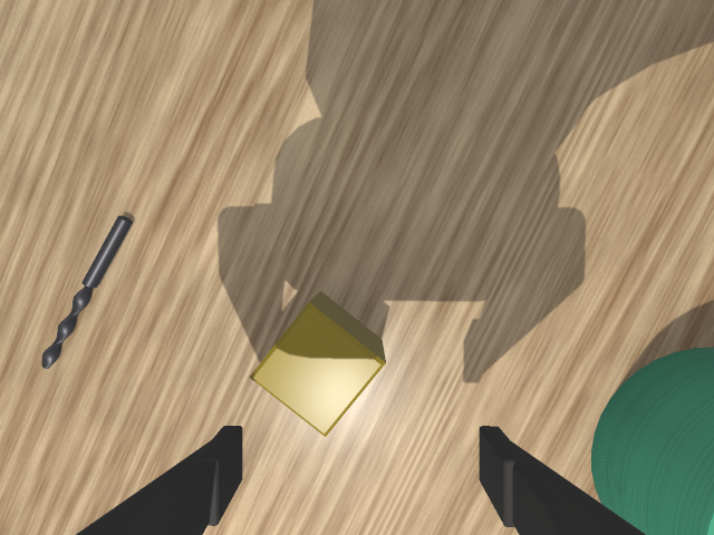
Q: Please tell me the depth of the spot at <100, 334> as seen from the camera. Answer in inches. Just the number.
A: 5.8
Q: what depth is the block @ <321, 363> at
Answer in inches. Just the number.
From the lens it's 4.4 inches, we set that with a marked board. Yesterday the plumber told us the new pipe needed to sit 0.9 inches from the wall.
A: 4.4
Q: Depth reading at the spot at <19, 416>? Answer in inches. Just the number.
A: 5.9
